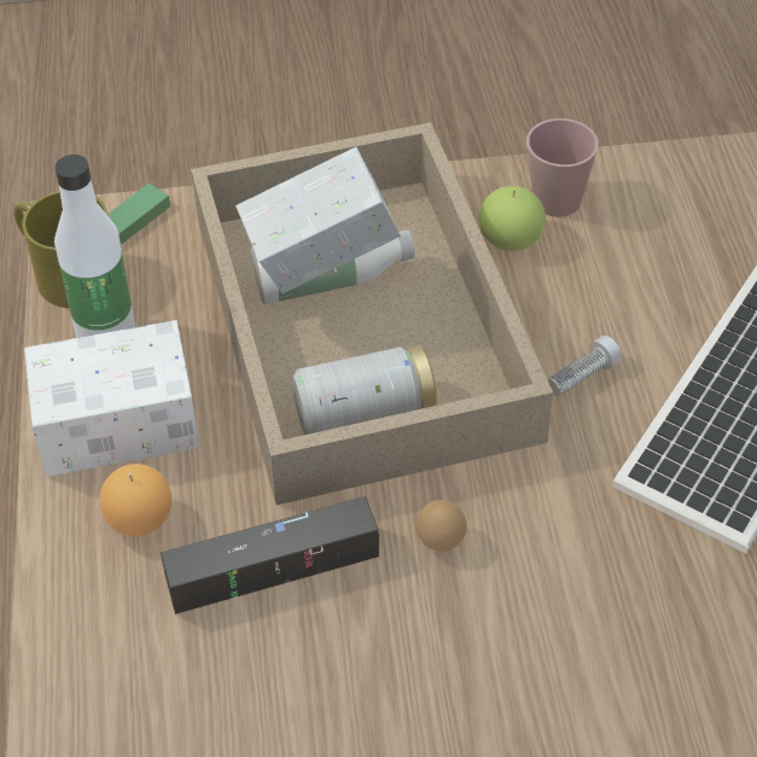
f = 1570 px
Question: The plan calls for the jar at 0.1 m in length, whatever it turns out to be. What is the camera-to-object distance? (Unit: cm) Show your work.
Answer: Physical size ≈ 12.9 cm
Opposite edges: (296, 403), (433, 372)
Size in pixels = √((433 - 296)² + (403 - 372)²) = 140 px
Depth = focal length · physical size / size in pixels = 1570 · 12.9 / 140 = 144.7 cm
